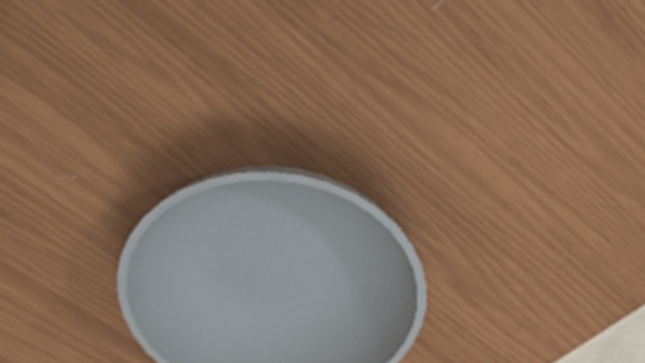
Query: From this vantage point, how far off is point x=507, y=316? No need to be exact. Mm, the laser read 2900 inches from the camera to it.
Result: 2900 inches can't be right. It looks like about 13 inches.
